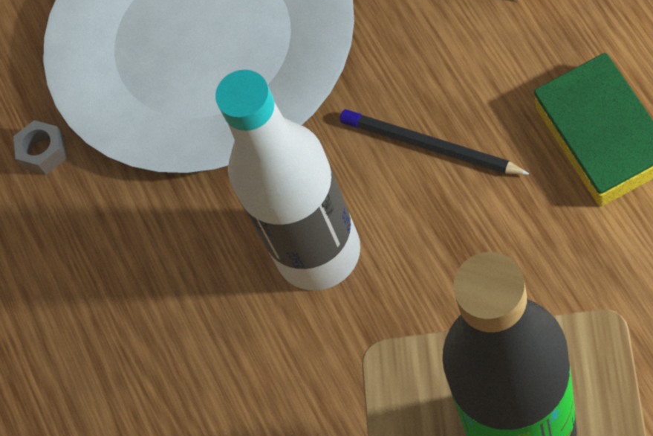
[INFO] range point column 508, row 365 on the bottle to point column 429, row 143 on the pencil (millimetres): 406
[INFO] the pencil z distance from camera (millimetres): 1076
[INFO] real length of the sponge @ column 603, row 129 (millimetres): 95
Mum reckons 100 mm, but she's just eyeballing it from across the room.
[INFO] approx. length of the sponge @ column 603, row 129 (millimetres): 95
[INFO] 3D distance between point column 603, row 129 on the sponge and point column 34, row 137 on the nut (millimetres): 413
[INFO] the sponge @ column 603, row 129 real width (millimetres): 63
